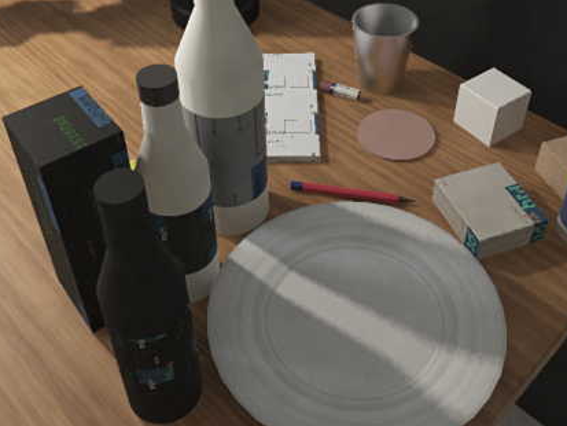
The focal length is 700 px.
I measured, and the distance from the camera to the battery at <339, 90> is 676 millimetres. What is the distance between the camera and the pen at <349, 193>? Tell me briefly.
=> That's 574 millimetres.
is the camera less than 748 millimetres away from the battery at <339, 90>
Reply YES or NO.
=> YES.
